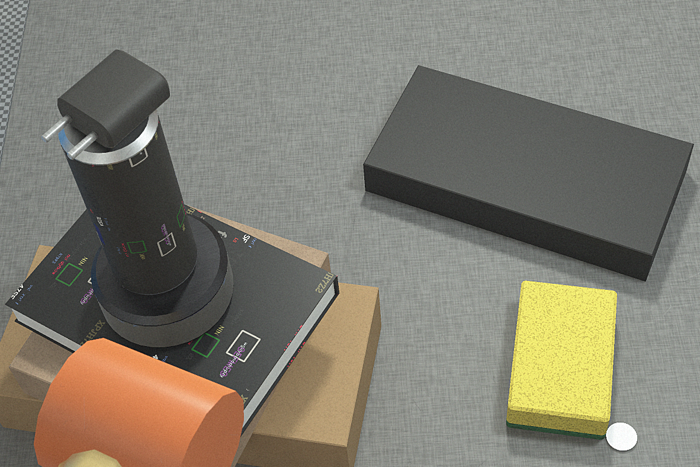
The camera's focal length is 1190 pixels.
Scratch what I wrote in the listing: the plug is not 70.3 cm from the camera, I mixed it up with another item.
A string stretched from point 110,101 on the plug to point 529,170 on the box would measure 39.1 cm.
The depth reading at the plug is 60.3 cm.
